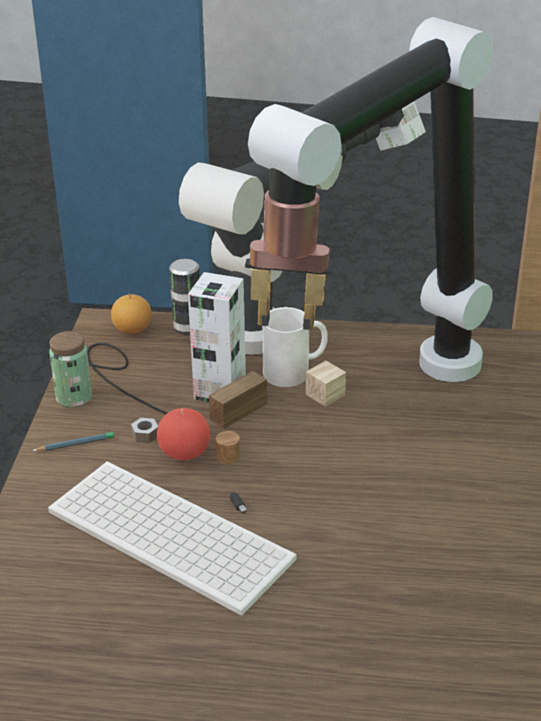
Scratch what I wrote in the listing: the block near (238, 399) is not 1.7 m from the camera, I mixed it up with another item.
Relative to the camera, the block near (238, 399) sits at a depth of 1.92 m.
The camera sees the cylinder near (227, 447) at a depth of 1.83 m.
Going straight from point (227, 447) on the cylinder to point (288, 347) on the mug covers 0.23 m.
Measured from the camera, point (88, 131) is 3.61 m away.
